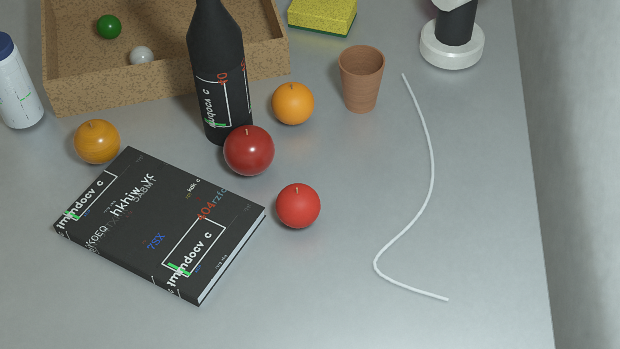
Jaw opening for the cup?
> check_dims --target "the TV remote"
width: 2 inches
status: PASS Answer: I'd say 2.4 inches.
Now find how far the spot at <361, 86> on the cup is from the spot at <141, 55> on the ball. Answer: Roughly 14.6 inches in a straight line.
